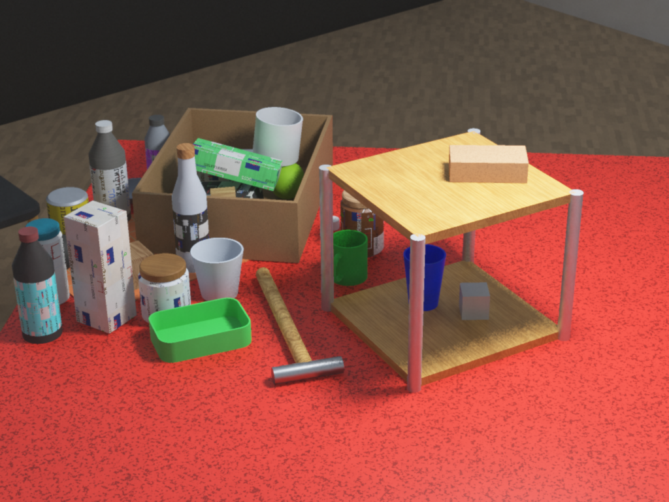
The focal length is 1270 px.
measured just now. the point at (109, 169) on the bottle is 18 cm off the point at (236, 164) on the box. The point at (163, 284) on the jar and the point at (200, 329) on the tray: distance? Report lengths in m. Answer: 0.08
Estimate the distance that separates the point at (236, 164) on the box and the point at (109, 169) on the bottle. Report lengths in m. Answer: 0.18
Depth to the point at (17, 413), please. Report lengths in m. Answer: 1.44
